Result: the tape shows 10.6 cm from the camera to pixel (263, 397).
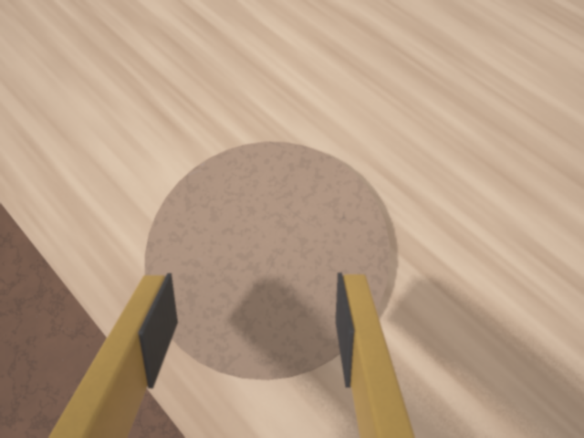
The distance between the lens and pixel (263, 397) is 10.6 cm.
